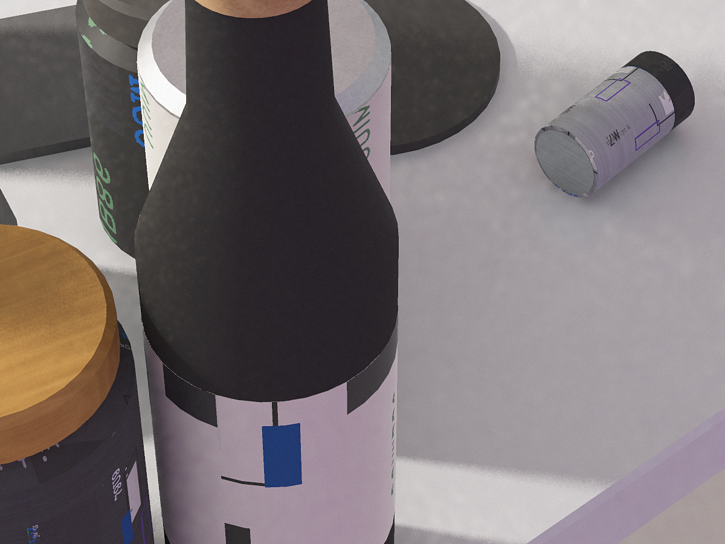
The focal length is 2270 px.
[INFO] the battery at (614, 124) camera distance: 709mm.
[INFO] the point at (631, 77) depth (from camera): 721mm.
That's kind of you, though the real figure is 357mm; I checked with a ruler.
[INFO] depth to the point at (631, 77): 357mm.
